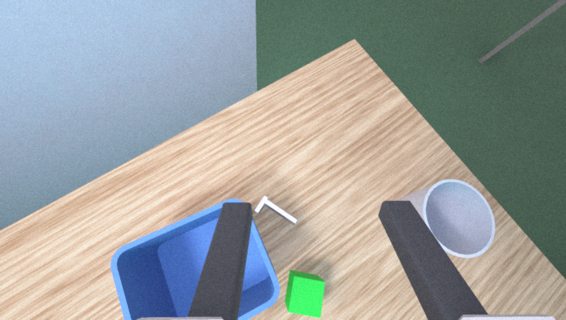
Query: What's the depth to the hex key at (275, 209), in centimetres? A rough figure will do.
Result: Approx. 29 cm
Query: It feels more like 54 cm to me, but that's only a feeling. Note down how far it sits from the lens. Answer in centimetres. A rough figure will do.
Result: Approx. 29 cm
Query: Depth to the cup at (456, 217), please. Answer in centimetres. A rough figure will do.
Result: Approx. 27 cm
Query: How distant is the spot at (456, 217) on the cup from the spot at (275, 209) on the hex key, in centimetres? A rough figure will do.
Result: Approx. 22 cm
